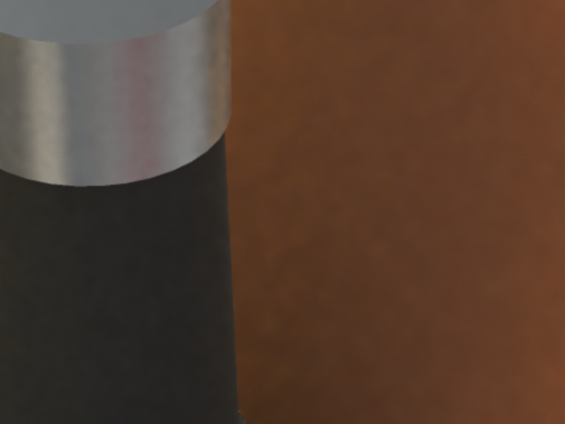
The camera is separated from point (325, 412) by 31.1 centimetres.
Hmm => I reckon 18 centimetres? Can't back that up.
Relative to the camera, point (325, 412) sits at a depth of 31.1 centimetres.
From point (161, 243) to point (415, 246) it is 9.1 centimetres.
